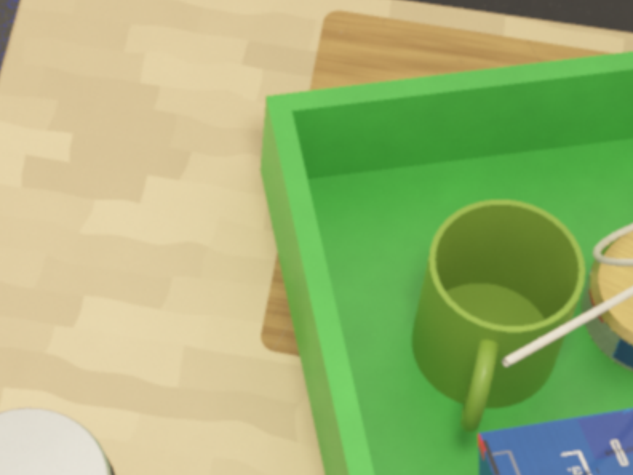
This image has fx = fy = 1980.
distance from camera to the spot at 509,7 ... 1.795 meters
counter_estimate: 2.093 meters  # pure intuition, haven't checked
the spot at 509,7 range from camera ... 1.795 meters
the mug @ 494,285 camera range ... 1.145 meters
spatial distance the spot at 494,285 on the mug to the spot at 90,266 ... 0.233 meters
